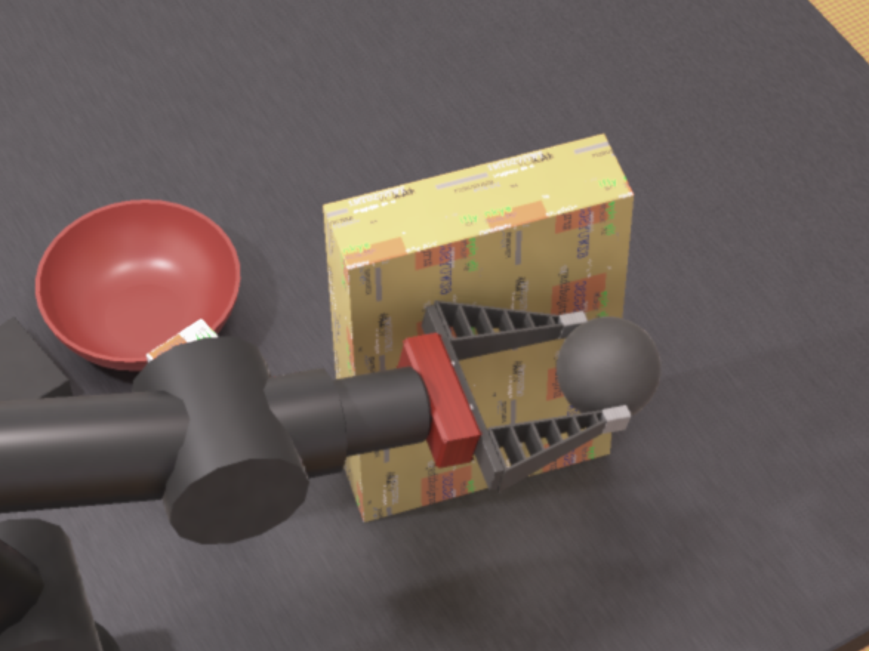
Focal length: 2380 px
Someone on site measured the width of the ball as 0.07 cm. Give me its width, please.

Roughly 0.07 m. The 0.07 cm figure must have the wrong number or unit.

